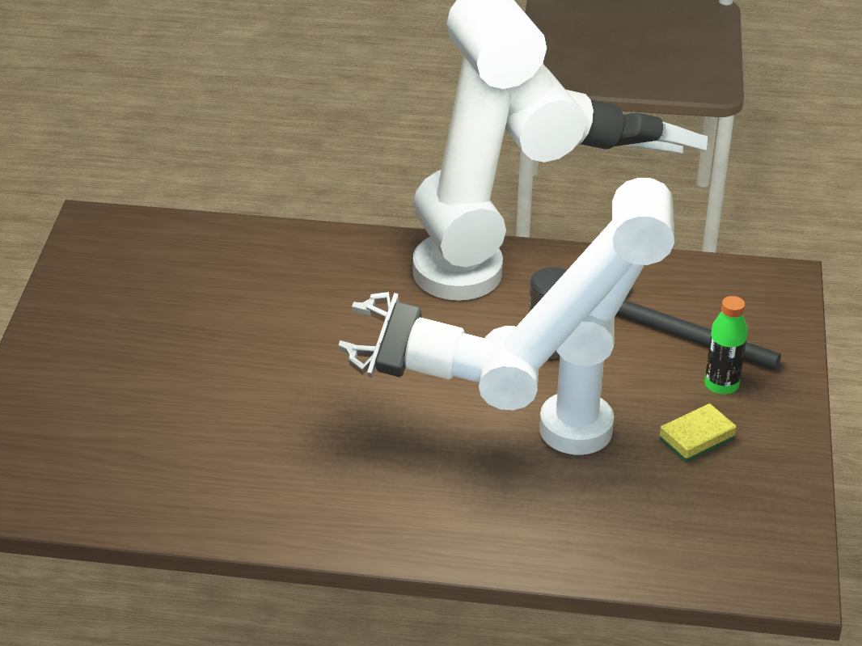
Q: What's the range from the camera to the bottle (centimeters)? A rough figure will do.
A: 263 centimetres
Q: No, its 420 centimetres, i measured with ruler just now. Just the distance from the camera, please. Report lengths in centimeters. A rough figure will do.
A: 420 centimetres
